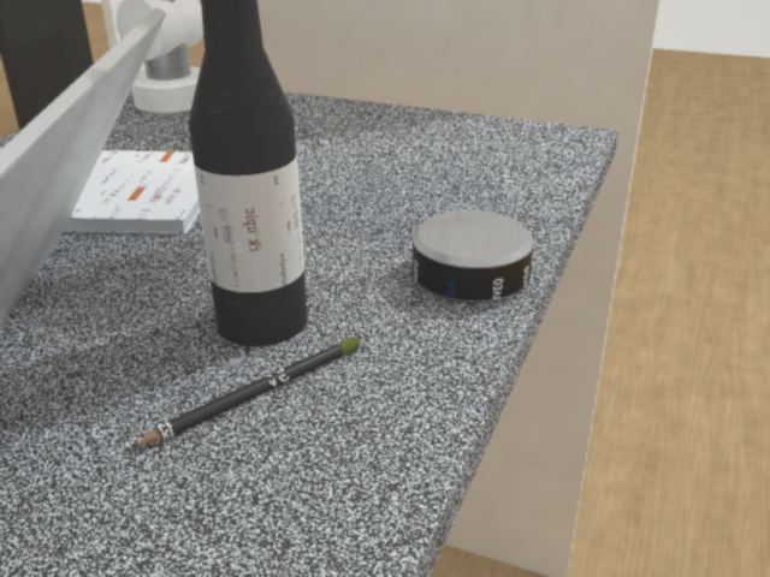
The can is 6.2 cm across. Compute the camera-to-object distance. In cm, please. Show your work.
Physical size = 6.2 cm (from the question)
Opposite edges: (413, 253), (531, 259)
Apparent size = √((531 - 413)² + (259 - 253)²) = 118 px
Focal length ≈ 790 px
Depth = focal length × physical size / apparent size = 790 × 6.2 / 118 = 41.5 cm
